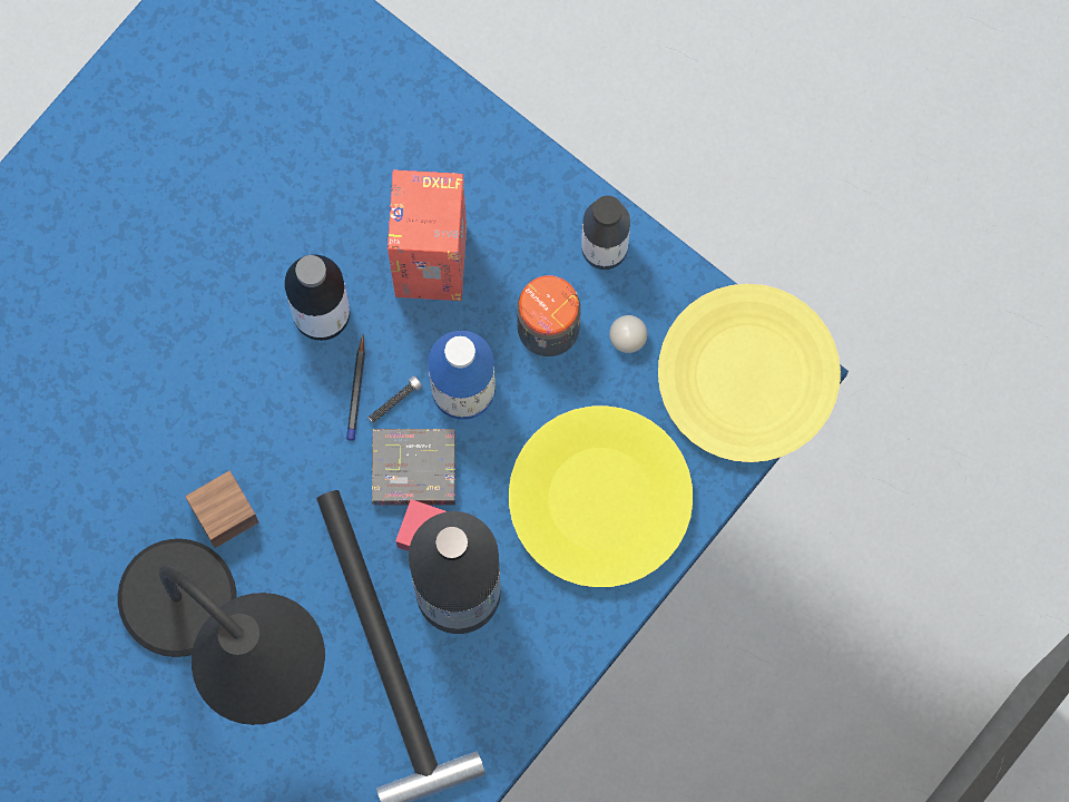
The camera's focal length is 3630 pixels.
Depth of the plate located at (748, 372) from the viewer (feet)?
12.5

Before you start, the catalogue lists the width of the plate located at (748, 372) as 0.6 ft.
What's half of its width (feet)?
0.3

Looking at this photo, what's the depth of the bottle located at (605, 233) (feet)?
11.8

